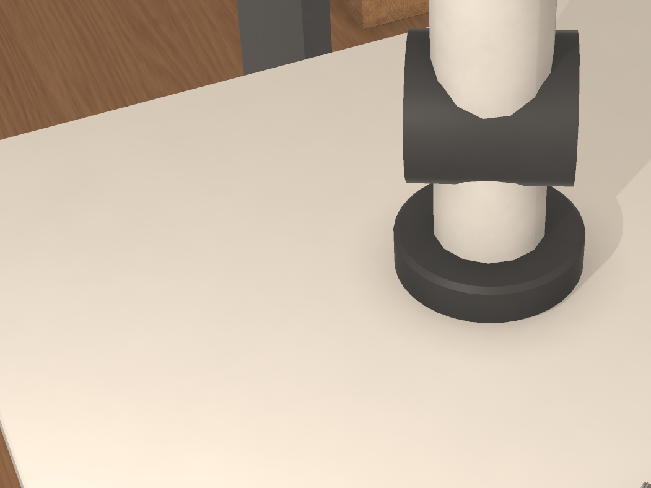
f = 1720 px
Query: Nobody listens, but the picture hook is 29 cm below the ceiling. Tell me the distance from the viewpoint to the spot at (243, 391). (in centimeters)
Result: 118
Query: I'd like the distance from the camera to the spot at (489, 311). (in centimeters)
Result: 121
